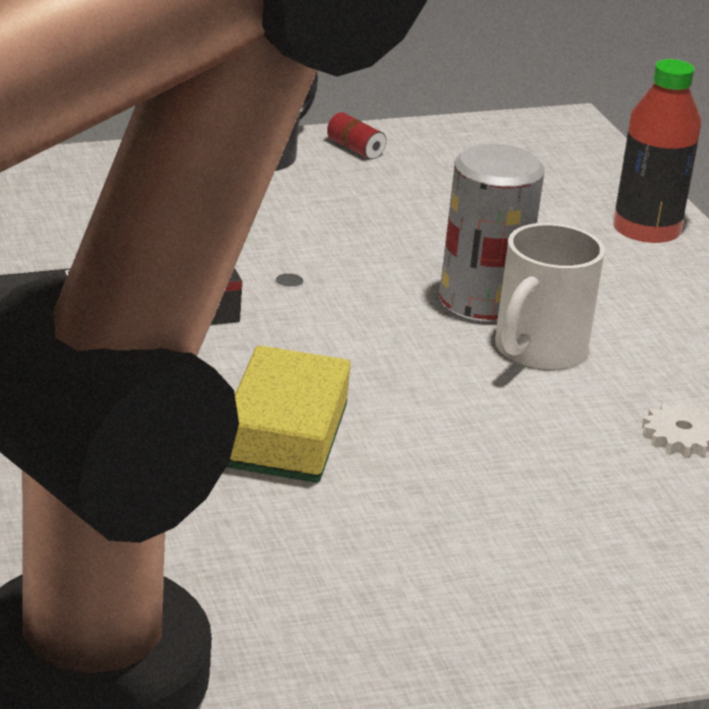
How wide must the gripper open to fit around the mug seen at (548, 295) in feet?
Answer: approx. 0.2ft
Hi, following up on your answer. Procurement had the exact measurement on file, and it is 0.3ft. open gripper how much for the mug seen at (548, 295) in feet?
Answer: 0.3ft
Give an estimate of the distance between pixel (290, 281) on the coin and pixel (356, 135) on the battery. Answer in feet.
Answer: approx. 1.1ft
